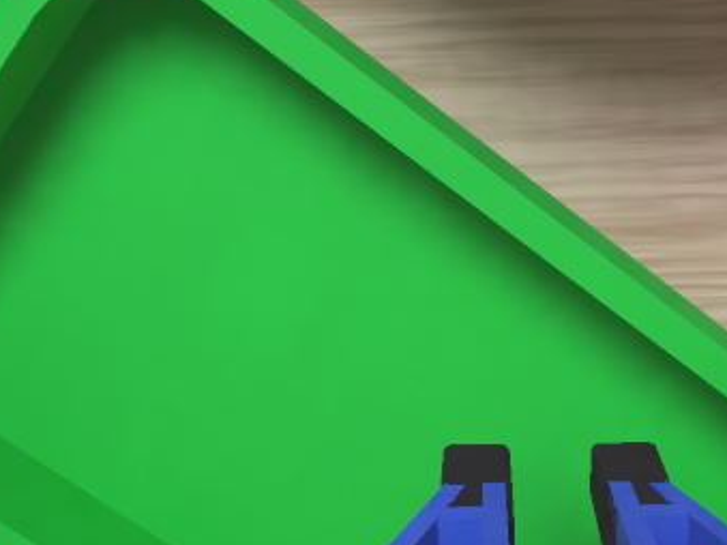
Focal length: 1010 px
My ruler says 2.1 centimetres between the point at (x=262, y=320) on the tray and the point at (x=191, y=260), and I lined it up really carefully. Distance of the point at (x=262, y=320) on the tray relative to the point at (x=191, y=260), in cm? Taking depth into account, the point at (x=262, y=320) on the tray and the point at (x=191, y=260) are 2.1 centimetres apart.
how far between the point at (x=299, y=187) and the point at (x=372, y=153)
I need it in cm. Measured in 3D, the distance from the point at (x=299, y=187) to the point at (x=372, y=153) is 1.8 centimetres.
